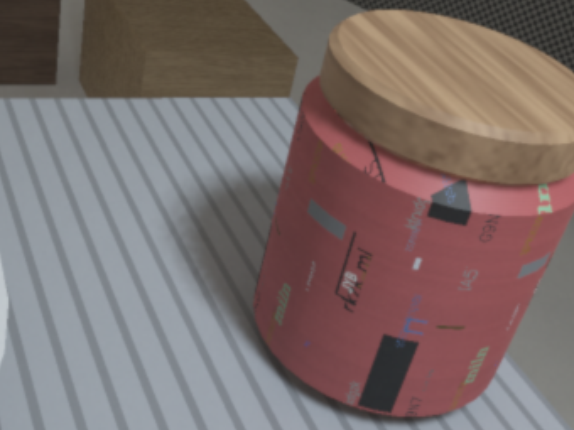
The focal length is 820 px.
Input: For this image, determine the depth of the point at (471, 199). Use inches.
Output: The depth is 7.5 inches.
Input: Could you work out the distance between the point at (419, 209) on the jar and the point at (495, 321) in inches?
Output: Close to 1.8 inches.
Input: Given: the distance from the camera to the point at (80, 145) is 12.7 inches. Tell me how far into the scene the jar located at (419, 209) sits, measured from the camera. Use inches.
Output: The depth is 7.5 inches.
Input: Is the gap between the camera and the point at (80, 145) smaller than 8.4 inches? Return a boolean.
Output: false
